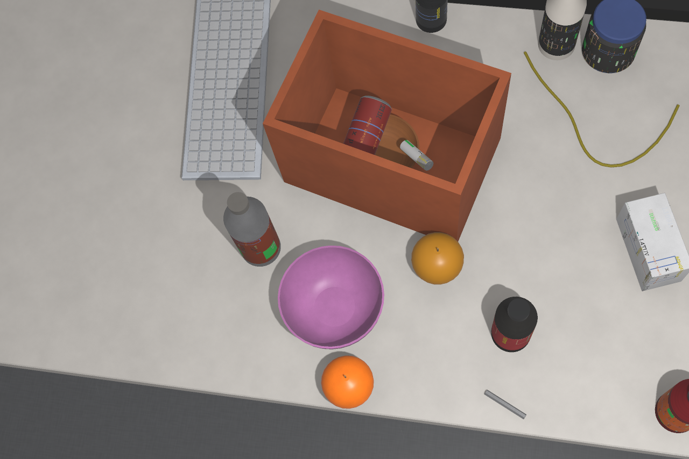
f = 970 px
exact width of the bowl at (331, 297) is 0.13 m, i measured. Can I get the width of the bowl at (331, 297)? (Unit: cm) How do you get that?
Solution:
True span ≈ 13.0 cm (from the question)
There's nothing to calculate: the width is 13.0 cm.
